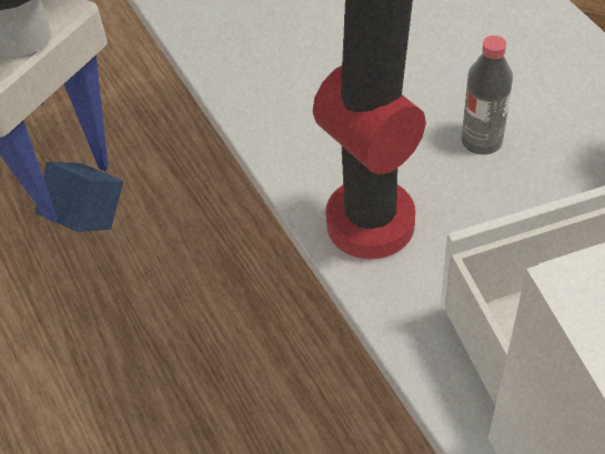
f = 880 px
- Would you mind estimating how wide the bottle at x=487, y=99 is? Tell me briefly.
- roughly 5.7cm
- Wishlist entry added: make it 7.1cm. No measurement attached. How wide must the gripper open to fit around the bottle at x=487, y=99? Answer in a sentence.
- That'd be about 5.7cm.
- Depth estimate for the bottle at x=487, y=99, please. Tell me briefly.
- Maybe 115.7cm.
